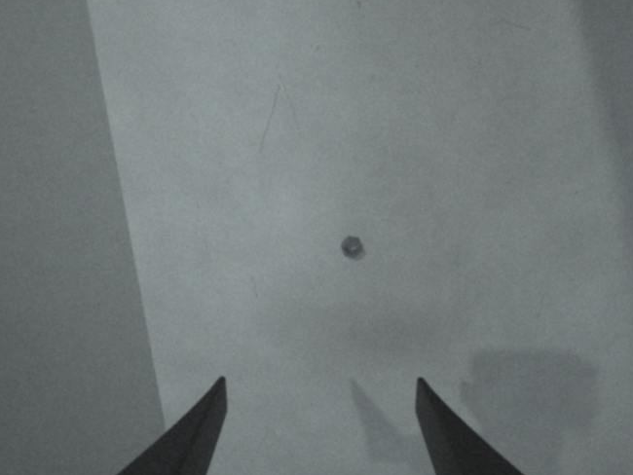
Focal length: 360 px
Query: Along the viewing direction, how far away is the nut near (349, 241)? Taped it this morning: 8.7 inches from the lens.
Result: That's 8.7 inches.
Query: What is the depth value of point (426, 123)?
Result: That's 7.5 inches.
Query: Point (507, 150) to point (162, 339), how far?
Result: 10.5 inches
